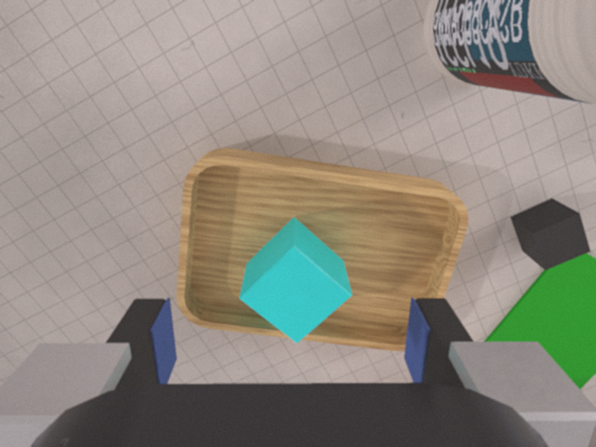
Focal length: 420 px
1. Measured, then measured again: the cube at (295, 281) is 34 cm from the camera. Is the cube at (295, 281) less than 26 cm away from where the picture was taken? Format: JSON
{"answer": false}
